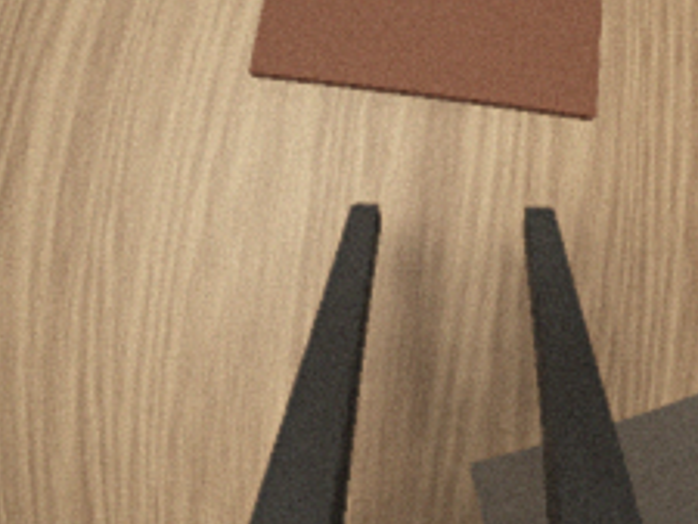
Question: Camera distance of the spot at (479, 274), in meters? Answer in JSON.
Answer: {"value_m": 0.136}

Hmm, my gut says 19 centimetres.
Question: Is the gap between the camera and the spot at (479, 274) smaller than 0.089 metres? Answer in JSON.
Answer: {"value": false}

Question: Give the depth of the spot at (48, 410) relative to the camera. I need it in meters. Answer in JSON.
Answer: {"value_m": 0.147}

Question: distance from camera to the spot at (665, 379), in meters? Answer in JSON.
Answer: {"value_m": 0.132}

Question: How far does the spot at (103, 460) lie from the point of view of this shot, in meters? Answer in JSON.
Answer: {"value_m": 0.146}

